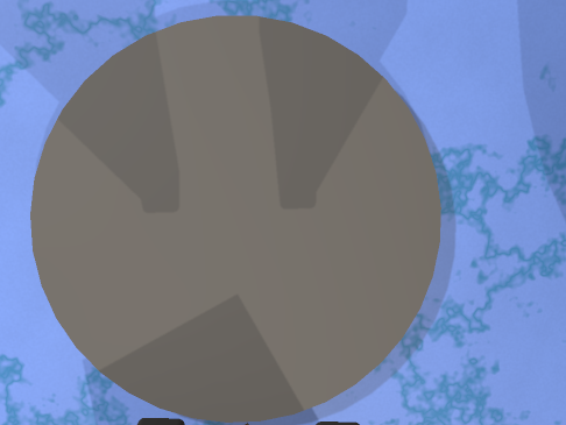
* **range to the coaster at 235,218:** 131mm
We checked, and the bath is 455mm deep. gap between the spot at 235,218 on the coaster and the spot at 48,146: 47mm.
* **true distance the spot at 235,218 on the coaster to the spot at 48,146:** 47mm
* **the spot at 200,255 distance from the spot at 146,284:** 15mm
